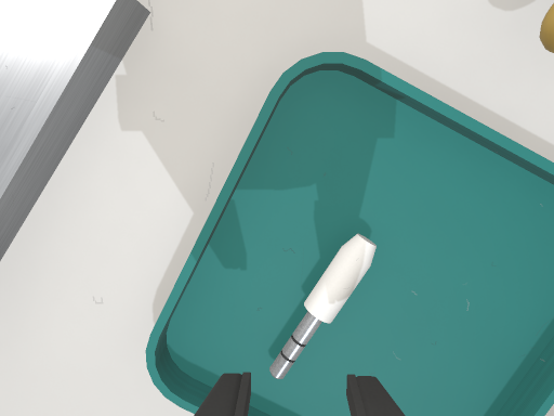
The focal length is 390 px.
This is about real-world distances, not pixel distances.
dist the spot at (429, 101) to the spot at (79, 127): 0.12 meters
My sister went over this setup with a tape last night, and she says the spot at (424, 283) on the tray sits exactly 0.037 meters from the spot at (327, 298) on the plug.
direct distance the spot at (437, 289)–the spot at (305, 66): 0.089 meters
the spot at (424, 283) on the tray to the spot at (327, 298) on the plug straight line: 0.037 meters
